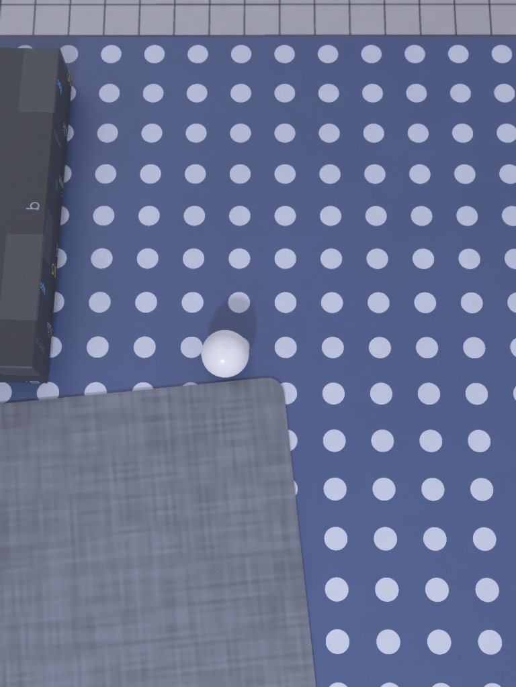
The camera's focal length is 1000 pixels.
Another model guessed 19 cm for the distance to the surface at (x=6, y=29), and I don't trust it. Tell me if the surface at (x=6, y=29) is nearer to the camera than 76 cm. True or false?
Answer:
False.
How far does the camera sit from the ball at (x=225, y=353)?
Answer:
Approximately 51.6 cm.
